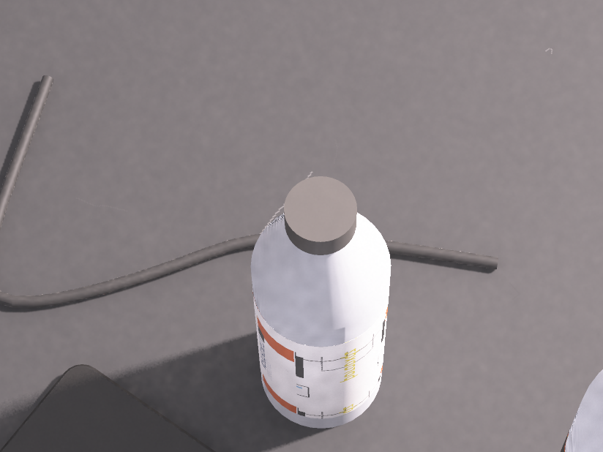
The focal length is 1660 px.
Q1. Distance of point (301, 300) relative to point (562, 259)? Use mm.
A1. 216

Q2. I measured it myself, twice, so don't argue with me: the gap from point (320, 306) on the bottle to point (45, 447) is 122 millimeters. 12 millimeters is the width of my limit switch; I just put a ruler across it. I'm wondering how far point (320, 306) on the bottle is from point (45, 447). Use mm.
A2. 122

